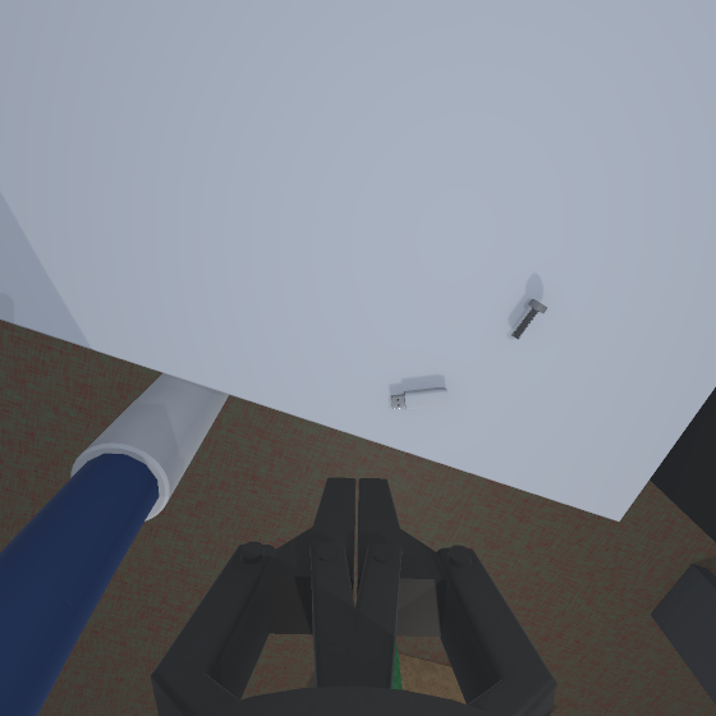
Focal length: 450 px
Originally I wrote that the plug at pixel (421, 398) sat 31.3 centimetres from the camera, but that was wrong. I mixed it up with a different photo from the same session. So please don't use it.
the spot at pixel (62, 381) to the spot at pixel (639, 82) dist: 133.3 centimetres
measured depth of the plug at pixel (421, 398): 40.5 centimetres
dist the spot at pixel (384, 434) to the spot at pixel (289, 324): 13.8 centimetres
